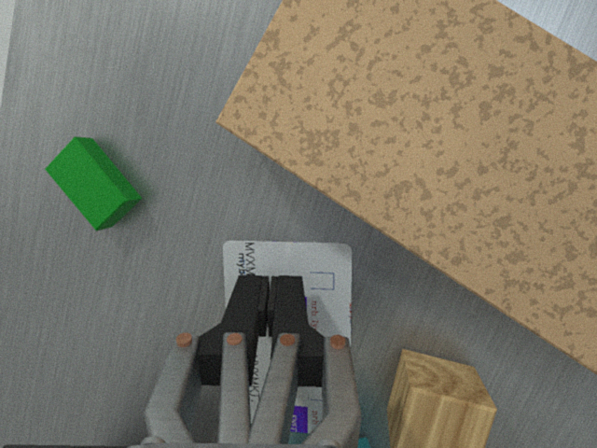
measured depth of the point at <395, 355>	15.5 cm.
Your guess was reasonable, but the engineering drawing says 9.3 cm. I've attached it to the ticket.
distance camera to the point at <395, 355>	9.3 cm.
